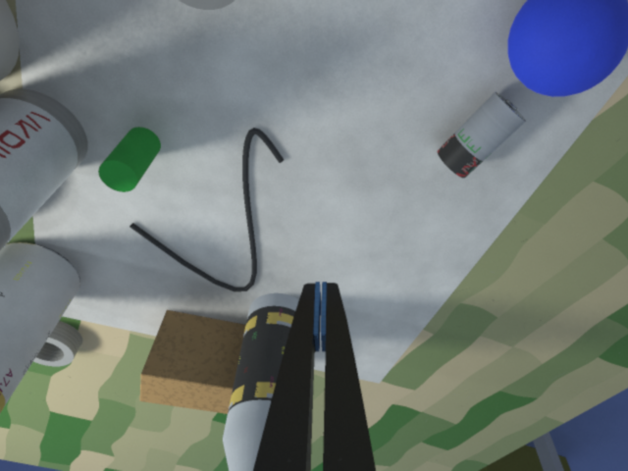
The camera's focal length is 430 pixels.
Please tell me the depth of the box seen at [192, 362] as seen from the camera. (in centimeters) 36.9
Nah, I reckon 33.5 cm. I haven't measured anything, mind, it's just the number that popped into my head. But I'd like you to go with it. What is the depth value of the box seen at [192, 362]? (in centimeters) 36.9
